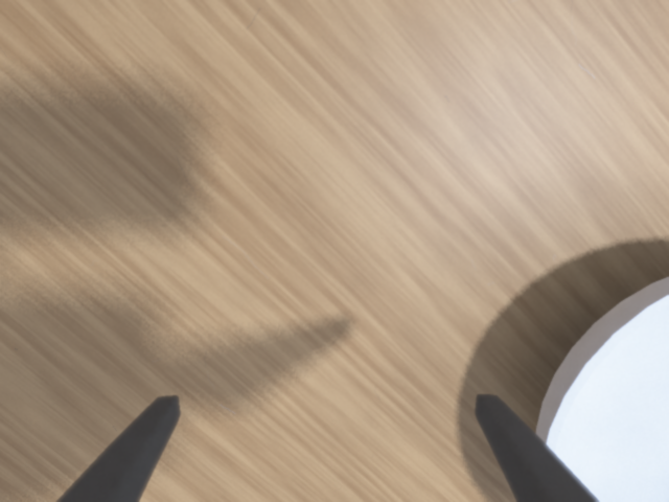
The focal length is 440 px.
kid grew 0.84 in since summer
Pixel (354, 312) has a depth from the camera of 6 in.
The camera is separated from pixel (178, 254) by 6 in.
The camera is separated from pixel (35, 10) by 5 in.
